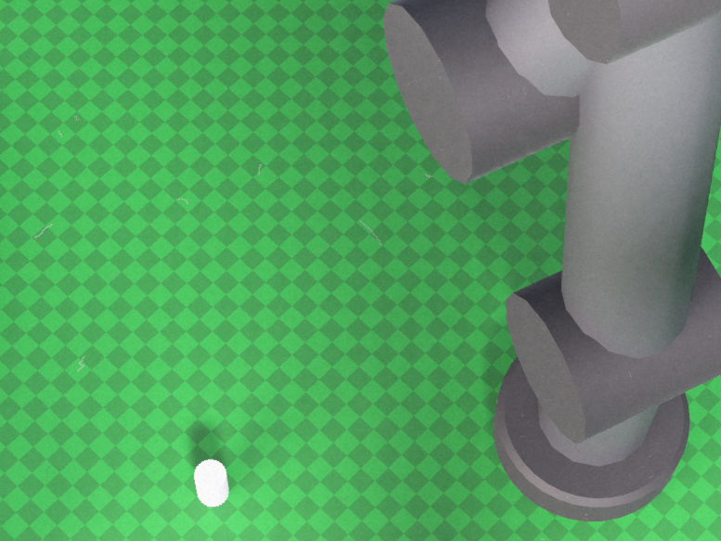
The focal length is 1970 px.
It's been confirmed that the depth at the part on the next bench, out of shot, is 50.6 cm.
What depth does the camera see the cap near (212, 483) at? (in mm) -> 1108 mm
